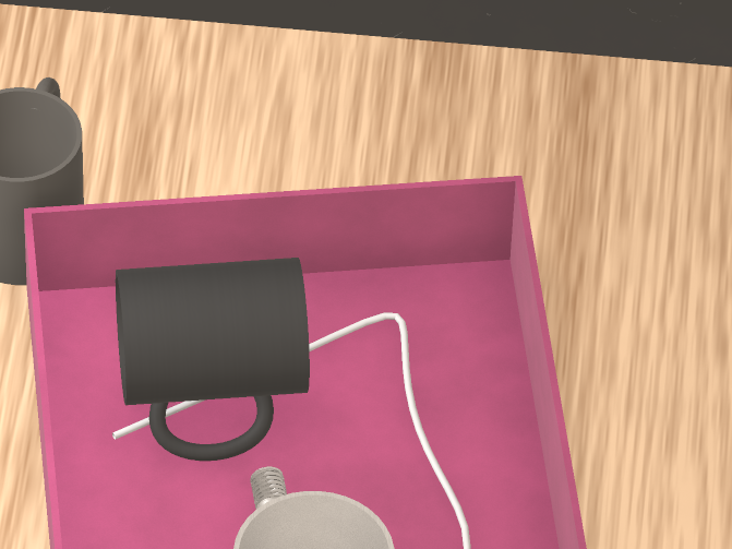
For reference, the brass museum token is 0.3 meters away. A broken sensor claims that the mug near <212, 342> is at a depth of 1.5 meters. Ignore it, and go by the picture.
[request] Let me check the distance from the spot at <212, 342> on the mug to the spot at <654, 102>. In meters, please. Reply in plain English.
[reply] The segment joining the spot at <212, 342> on the mug and the spot at <654, 102> has a length of 0.4 meters.
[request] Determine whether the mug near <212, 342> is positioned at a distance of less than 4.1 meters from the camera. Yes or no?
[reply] yes
